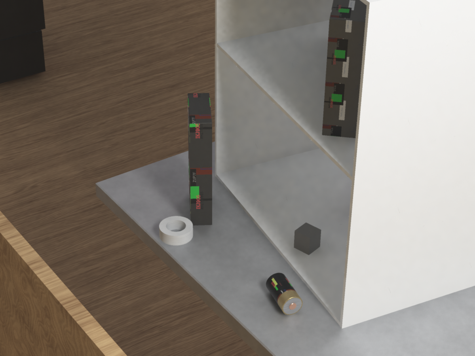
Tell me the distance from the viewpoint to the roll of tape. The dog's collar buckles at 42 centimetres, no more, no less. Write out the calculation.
Physical size ≈ 5.3 cm
Opposite edges: (159, 230), (192, 230)
Size in the image = 192 − 159 = 33 px
Focal length ≈ 1110 px
Distance from the camera = focal length × physical size ÷ size in the image = 1110 × 5.3 ÷ 33 = 178.3 cm
